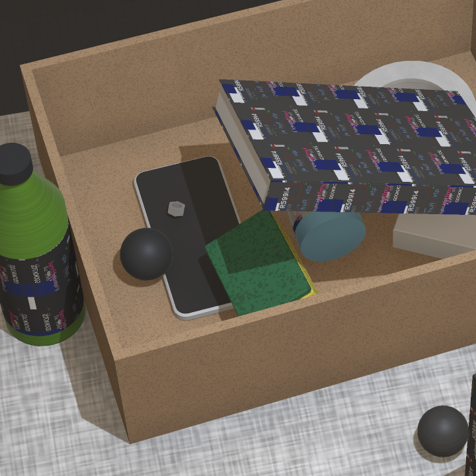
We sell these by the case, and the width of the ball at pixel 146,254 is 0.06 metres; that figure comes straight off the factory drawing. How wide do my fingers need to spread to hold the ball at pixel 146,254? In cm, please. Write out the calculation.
Physical size ≈ 6.0 cm (from the question)
No estimate is needed, so the answer is 6.0 cm.
